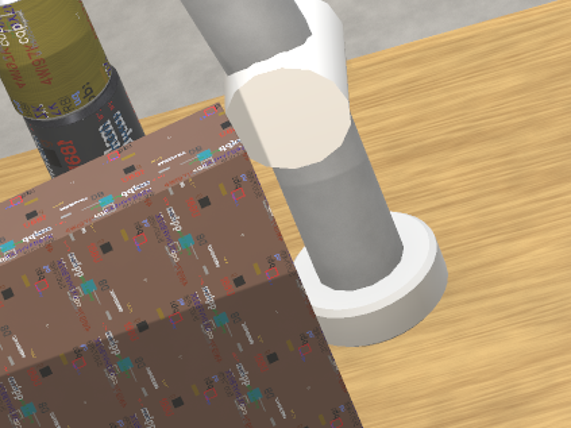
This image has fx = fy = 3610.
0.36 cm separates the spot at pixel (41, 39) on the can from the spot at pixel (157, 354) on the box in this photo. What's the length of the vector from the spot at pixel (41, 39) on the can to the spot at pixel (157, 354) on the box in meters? About 0.36 meters, going by the photo. Is 0.36 cm a typo?
